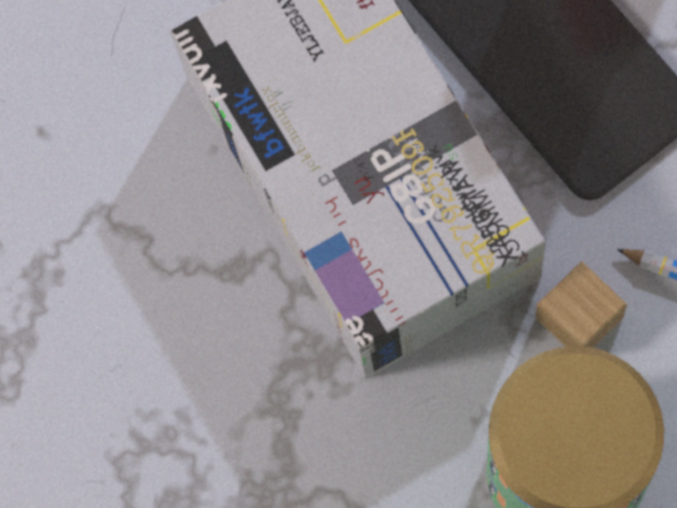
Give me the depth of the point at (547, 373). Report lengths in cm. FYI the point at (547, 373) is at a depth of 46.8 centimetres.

46.8 centimetres

